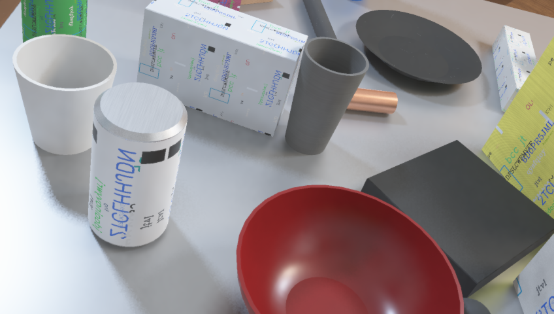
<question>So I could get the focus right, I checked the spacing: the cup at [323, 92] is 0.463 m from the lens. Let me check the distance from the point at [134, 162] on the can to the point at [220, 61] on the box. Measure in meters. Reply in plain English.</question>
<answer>The Euclidean distance from the point at [134, 162] on the can to the point at [220, 61] on the box measures 0.172 meters.</answer>
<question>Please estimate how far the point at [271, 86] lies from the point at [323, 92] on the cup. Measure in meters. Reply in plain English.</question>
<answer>The straight-line distance between the point at [323, 92] on the cup and the point at [271, 86] is 0.049 meters.</answer>
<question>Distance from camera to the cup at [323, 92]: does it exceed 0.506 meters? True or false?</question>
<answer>false</answer>
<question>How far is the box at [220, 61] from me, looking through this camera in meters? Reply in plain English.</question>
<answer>Seen from the camera, the box at [220, 61] lies at a depth of 0.484 meters.</answer>
